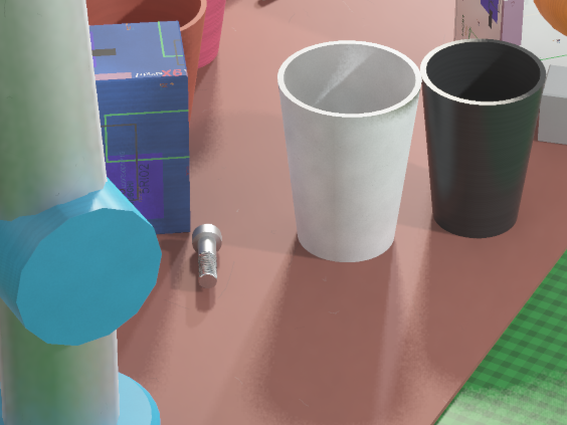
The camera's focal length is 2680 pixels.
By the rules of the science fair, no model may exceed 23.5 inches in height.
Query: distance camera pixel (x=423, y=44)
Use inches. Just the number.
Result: 62.5
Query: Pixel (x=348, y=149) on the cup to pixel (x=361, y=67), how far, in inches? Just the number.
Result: 2.6
